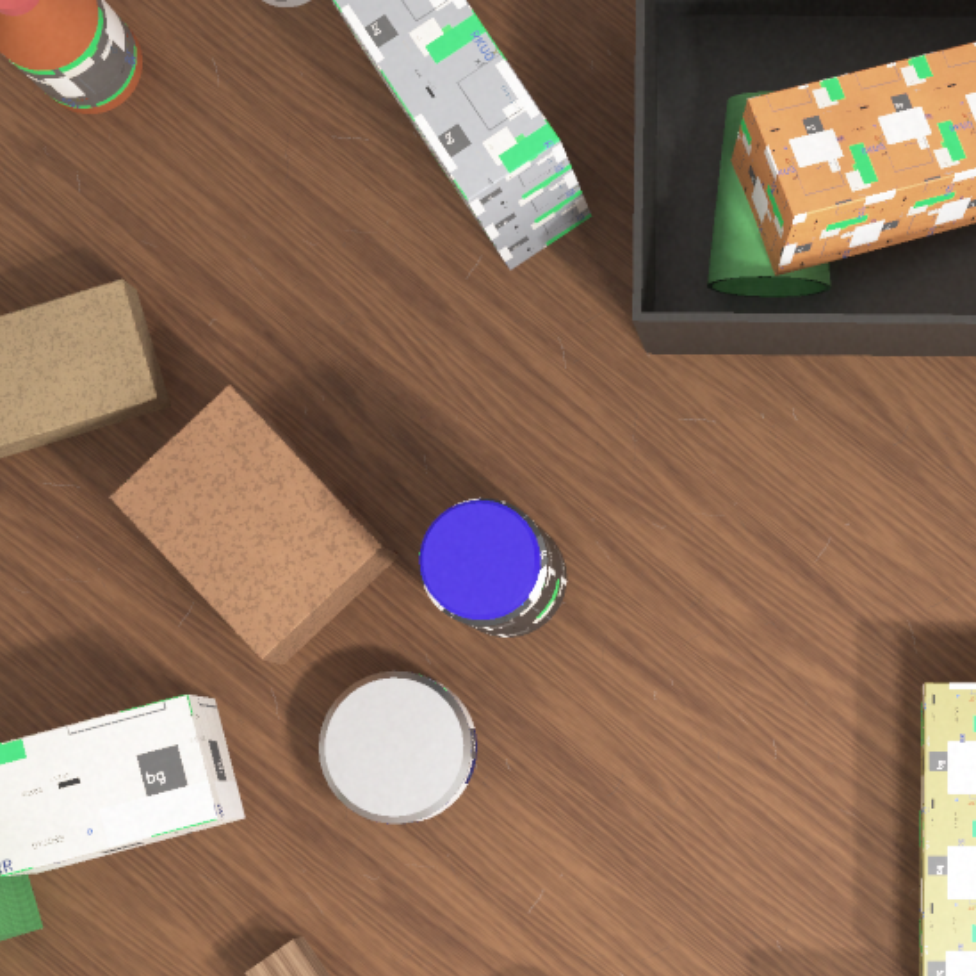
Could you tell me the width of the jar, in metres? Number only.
0.07

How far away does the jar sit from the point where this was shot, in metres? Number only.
1.58

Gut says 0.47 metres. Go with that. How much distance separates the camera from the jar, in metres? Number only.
1.58

